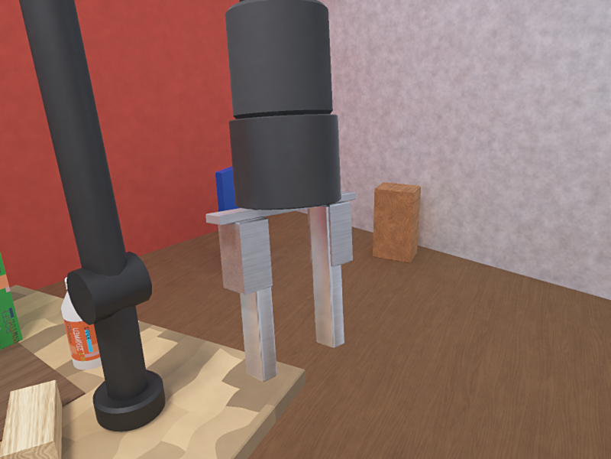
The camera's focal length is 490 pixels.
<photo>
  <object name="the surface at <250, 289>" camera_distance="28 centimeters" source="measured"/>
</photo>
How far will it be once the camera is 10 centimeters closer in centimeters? 18 centimeters.
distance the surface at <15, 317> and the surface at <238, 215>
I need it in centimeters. 55.1 centimeters.
